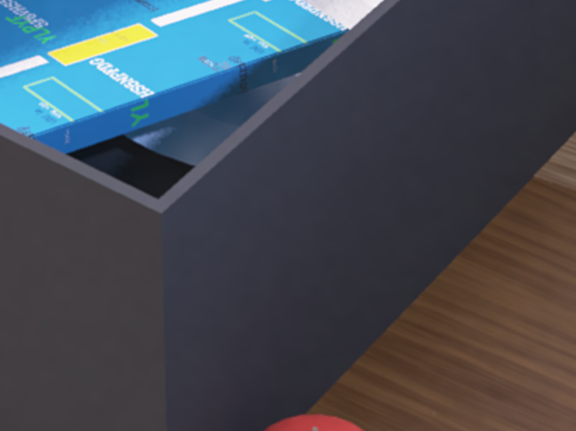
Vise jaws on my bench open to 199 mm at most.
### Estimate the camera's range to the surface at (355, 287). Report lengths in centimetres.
135.4 centimetres, roughly.

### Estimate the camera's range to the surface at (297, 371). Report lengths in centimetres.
Roughly 133.6 centimetres from the viewpoint.

